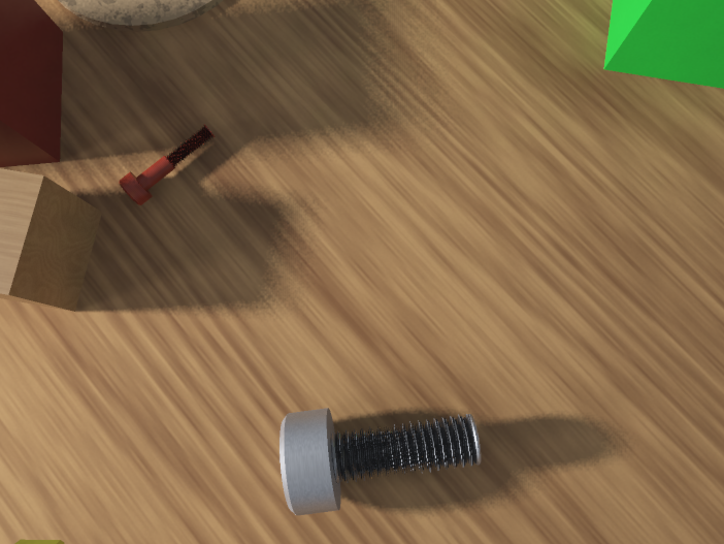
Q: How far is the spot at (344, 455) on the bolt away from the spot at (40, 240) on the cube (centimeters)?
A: 11.6
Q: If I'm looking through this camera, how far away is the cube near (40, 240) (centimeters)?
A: 18.2
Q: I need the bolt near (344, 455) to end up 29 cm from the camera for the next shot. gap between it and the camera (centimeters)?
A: 17.6
